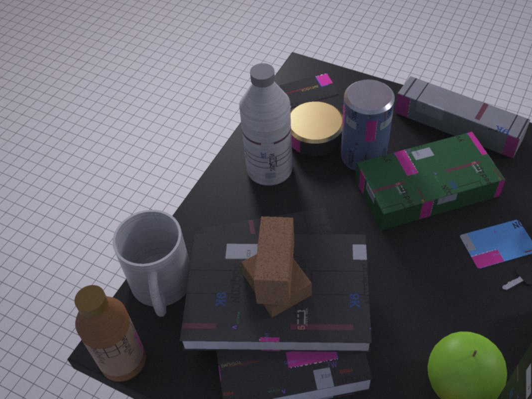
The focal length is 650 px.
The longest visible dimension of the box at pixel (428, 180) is 182 millimetres.
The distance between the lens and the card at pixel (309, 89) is 1033 millimetres.
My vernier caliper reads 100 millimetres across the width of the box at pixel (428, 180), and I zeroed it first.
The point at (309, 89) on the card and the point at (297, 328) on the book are 450 millimetres apart.
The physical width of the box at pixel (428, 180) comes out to 100 millimetres.
